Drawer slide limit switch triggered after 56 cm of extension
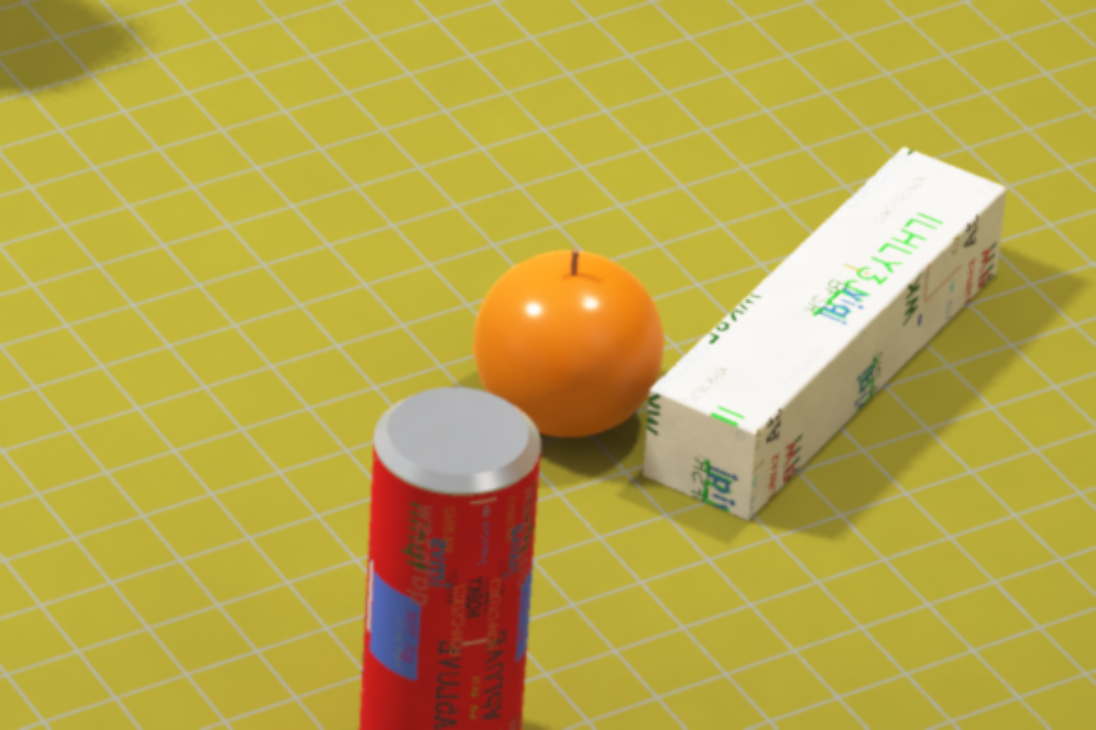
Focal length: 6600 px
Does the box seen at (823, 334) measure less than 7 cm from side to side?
yes
